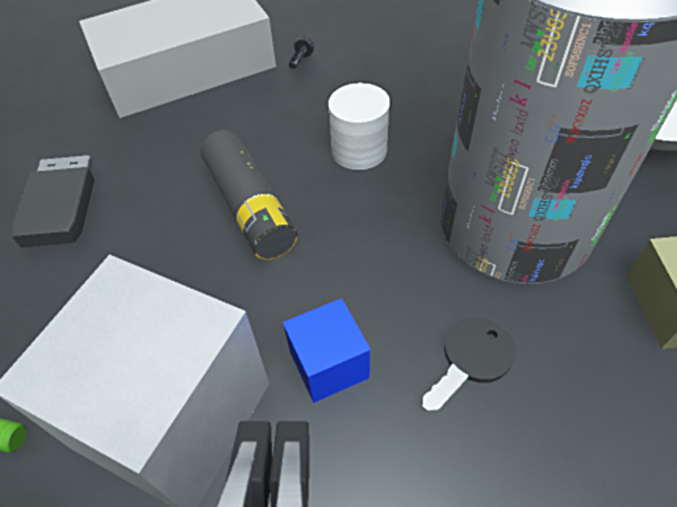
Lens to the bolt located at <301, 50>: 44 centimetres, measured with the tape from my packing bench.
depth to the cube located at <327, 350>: 25.5 centimetres.
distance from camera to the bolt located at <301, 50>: 44 centimetres.
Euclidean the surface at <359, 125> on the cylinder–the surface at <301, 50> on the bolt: 13.4 centimetres.
